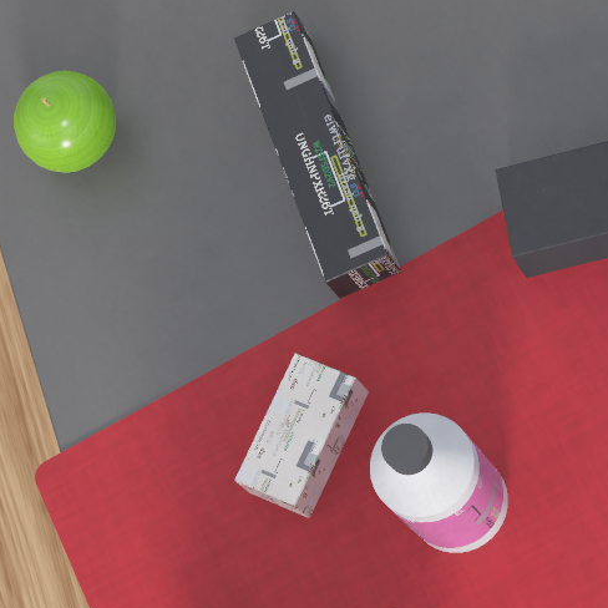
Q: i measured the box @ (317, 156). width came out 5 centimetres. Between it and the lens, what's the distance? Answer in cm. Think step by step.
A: Actual size ≈ 5.0 cm (as stated)
Edges: (283, 167), (351, 141)
Apparent size = √((351 − 283)² + (167 − 141)²) = 73 px
Focal length ≈ 2880 px
Depth = focal length × actual size ÷ apparent size = 2880 × 5.0 ÷ 73 = 197.3 cm
